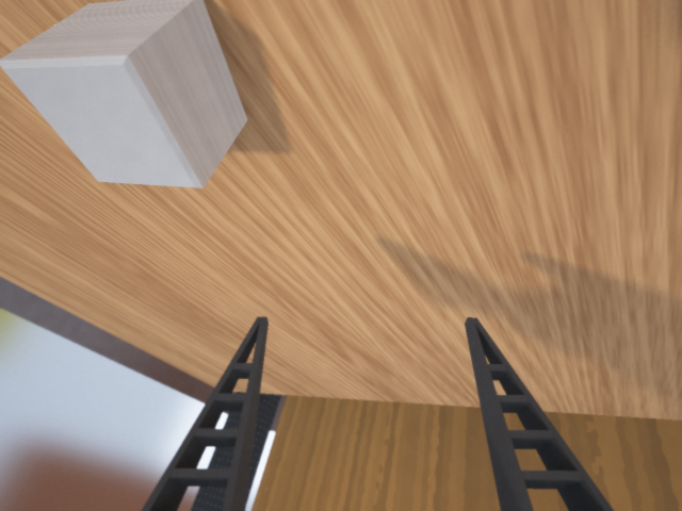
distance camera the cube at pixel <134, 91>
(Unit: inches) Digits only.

3.7

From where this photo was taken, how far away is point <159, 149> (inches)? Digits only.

4.3

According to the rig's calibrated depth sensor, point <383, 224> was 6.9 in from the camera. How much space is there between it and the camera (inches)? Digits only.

6.9

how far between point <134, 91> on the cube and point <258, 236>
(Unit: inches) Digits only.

4.7

